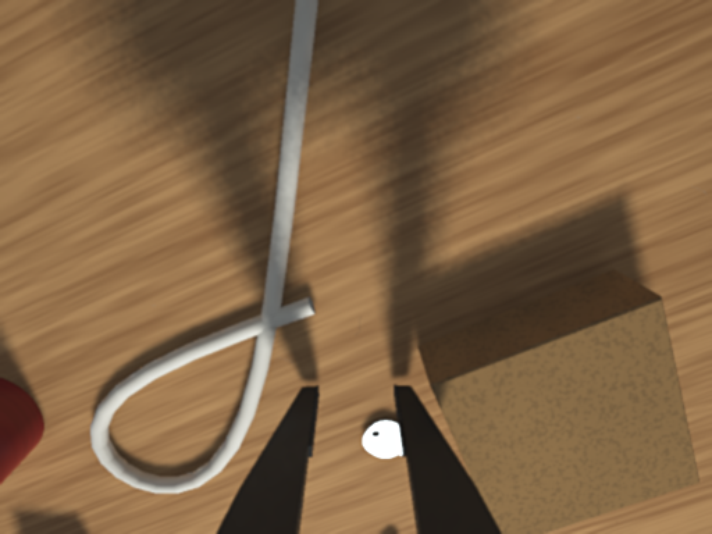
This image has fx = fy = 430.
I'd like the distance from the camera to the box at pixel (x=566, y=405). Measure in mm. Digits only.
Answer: 153
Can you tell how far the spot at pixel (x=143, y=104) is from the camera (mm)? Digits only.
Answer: 141
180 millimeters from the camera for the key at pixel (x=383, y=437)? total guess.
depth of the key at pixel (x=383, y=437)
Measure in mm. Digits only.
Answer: 185
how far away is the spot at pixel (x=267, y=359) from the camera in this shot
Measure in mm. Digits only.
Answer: 168
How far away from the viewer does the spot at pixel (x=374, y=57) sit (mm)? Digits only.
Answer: 138
